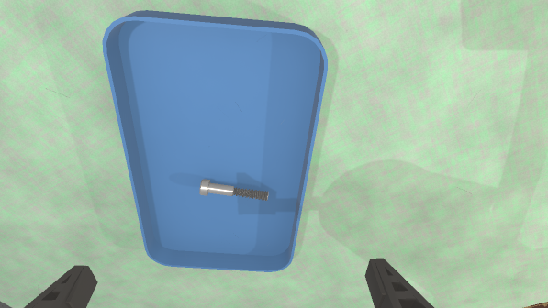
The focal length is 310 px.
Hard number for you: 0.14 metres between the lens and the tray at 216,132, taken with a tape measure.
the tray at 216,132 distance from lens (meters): 0.14
